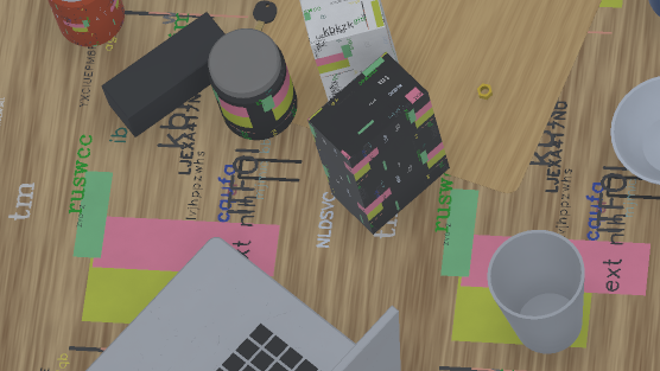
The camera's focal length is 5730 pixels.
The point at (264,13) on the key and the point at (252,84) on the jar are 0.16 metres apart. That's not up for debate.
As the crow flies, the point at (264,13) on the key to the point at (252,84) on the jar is 0.16 metres.
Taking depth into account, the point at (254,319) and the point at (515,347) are 0.24 metres apart.
